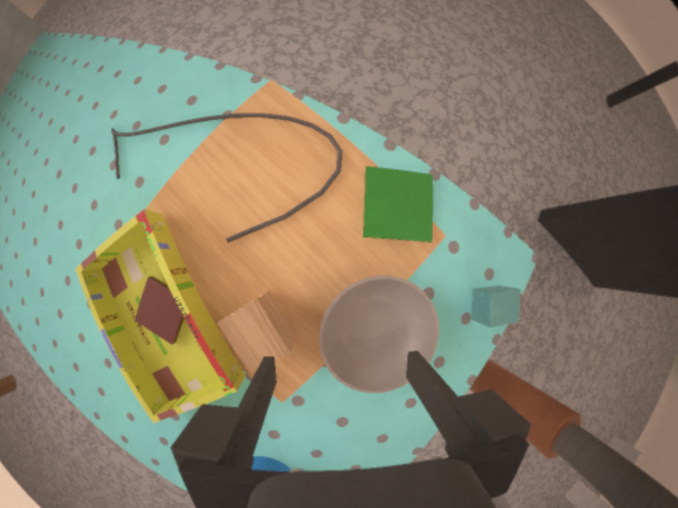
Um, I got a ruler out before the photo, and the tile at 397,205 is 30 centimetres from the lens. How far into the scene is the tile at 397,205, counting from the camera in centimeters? 30 centimetres
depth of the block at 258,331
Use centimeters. 22.9 centimetres
